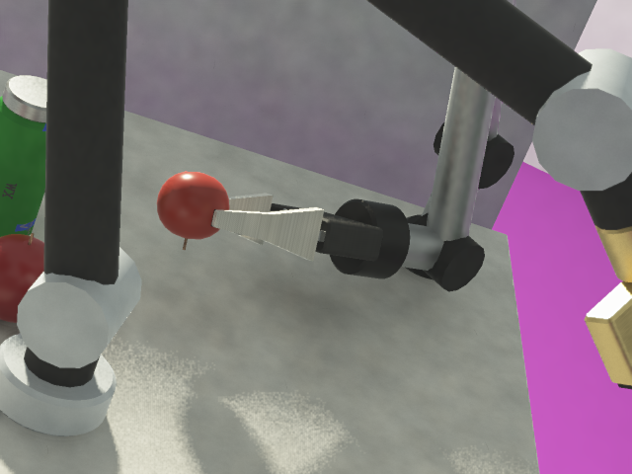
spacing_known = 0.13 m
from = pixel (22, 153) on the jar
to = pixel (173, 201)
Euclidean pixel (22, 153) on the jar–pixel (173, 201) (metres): 0.13
